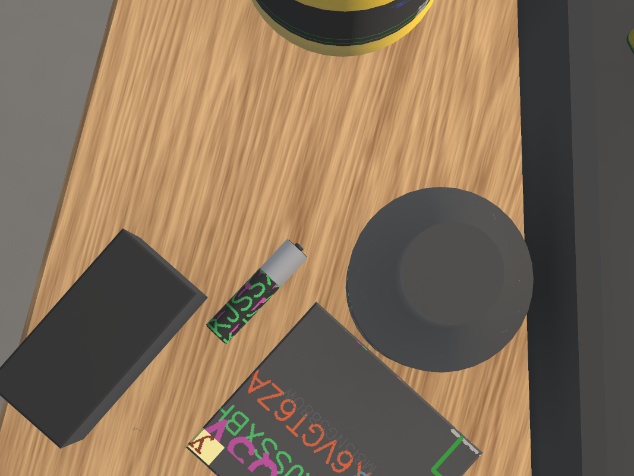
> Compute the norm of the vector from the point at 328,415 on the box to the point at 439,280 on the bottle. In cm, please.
about 21.3 cm
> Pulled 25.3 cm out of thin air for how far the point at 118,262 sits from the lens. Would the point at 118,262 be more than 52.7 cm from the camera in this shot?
yes
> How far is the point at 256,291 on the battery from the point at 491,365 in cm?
about 9.1 cm
